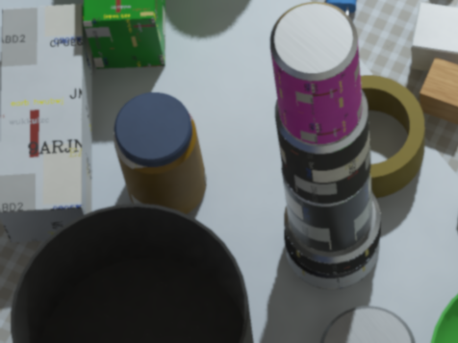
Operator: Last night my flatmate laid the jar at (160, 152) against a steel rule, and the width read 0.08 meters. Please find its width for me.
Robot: 0.08 meters
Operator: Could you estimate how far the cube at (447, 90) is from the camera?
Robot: 2.44 meters
